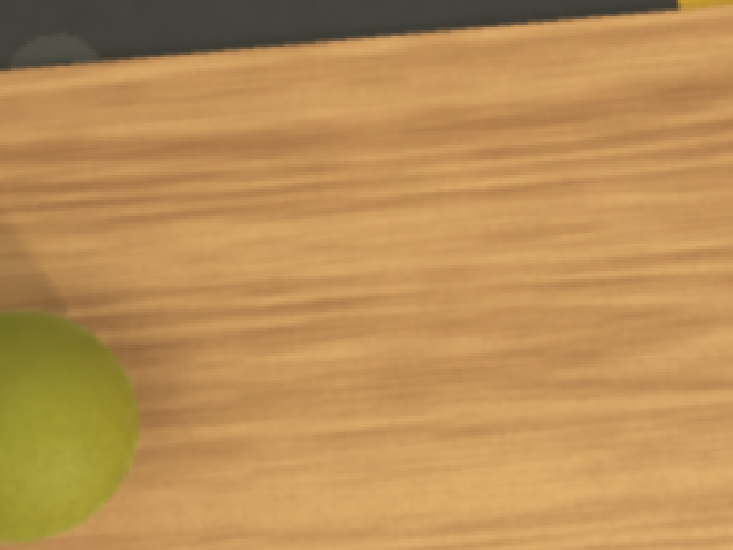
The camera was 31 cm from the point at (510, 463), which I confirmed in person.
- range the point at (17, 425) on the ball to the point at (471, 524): 12.2 cm.
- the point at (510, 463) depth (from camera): 31 cm.
